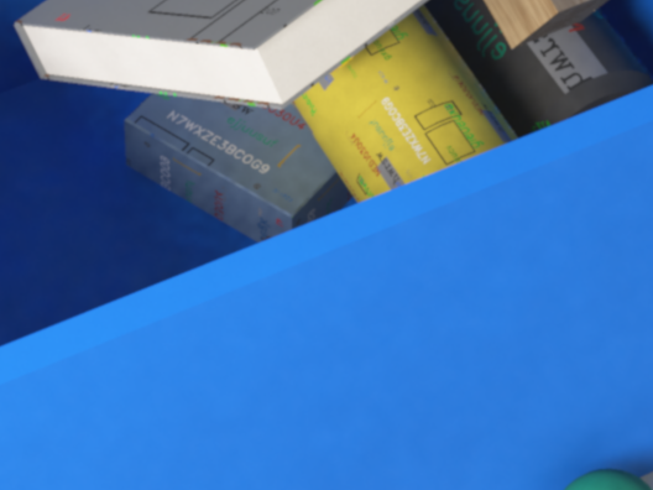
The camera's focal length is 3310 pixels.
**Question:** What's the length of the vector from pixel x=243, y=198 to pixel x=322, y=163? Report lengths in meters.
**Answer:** 0.03 meters

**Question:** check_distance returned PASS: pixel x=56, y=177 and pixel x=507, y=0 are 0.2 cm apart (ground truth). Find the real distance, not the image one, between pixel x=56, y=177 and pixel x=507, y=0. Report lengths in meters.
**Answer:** About 0.2 meters, going by the photo. Is 0.2 cm a typo?

